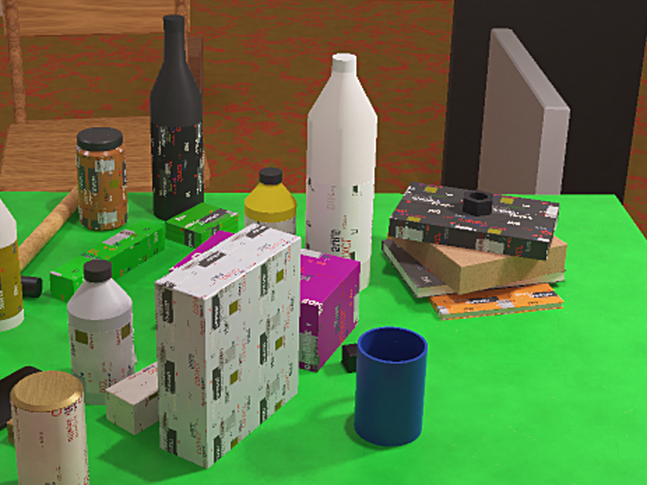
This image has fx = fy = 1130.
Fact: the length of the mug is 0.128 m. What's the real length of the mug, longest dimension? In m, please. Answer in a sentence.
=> No need to estimate: it's 0.128 m.
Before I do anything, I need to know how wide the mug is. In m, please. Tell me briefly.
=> 0.073 m wide.
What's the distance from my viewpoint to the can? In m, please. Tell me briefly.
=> Depth: 1.072 m.
